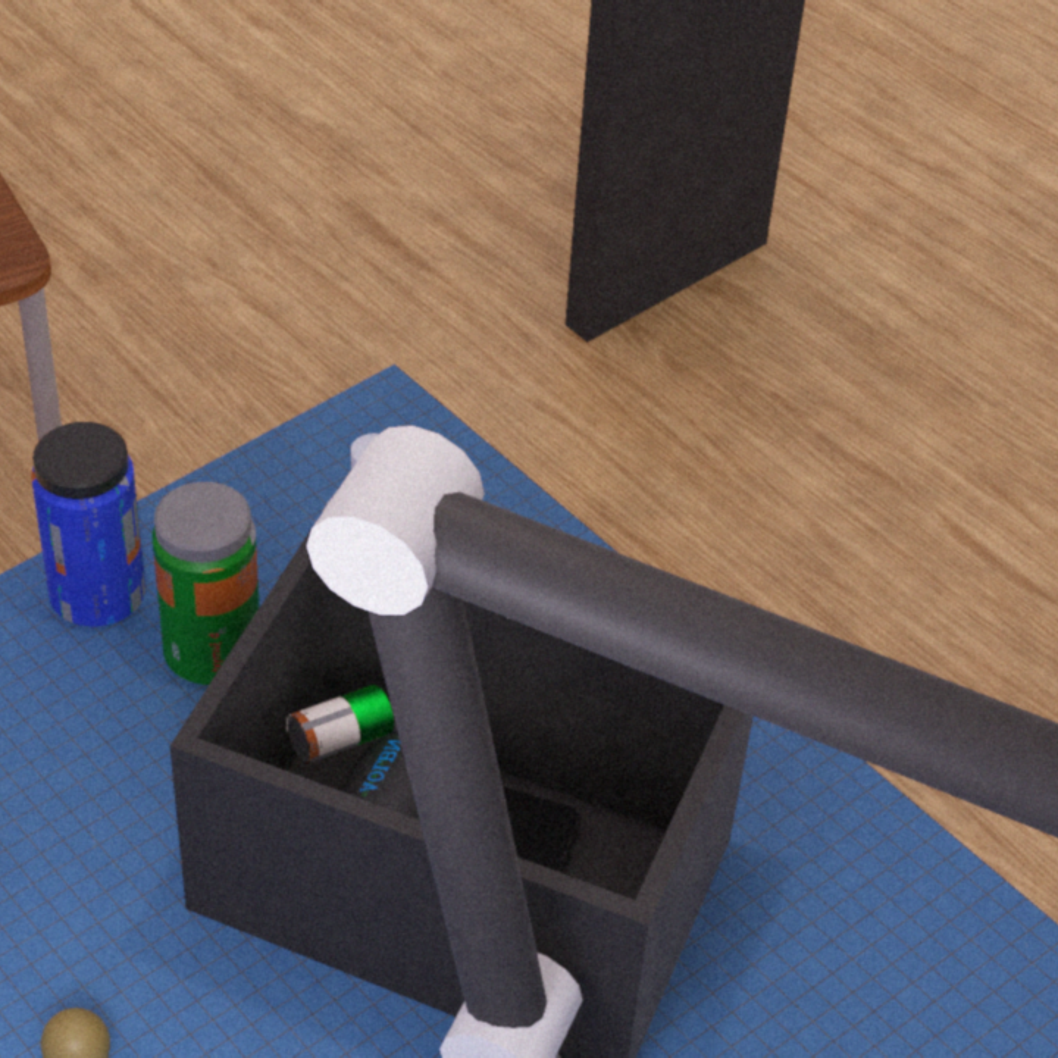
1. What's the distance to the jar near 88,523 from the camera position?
Depth: 160 centimetres.
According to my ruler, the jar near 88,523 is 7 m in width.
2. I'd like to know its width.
Roughly 7 centimetres. The 7 m figure must have the wrong number or unit.
